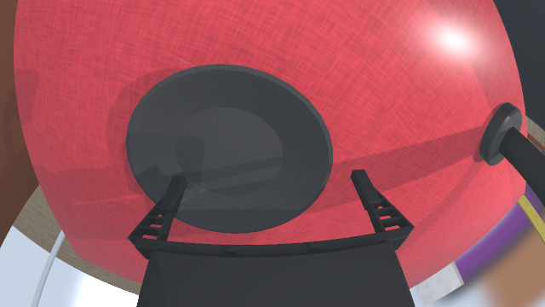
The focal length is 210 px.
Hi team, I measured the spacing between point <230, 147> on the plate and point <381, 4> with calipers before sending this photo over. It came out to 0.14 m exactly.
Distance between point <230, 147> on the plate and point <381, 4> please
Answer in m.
That's given as 0.14 m.

